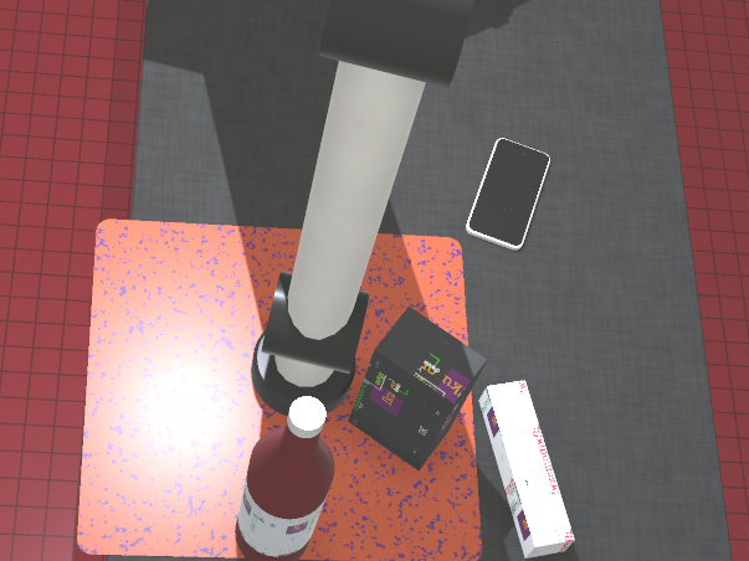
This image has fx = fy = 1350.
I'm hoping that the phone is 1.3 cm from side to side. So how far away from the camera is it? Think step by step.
Actual size ~ 6.6 cm
Opposite edges: (481, 184), (535, 203)
Size in pixels = sqrt((535 - 481)**2 + (203 - 184)**2) = 57 px
Depth = focal length * actual size / size in pixels = 1350 * 6.6 / 57 = 156.3 cm
